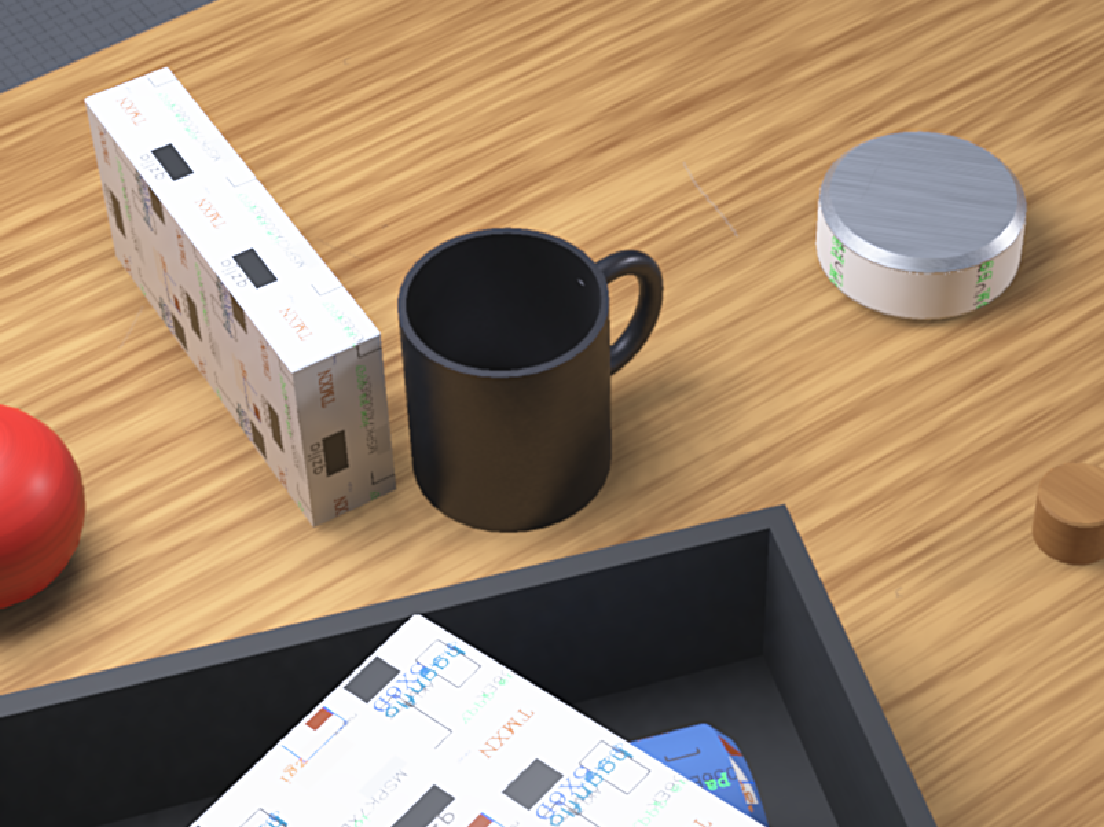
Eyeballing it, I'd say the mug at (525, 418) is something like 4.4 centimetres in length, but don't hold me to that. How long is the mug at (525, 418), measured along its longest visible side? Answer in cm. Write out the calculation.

Depth ≈ 101.2 cm
Endpoints: (485, 529), (543, 232)
Size in the image = √((543 - 485)² + (529 - 232)²) = 303 px
Focal length ≈ 2680 px
Physical size = depth × size in the image / focal length = 101.2 × 303 / 2680 = 11.4 cm
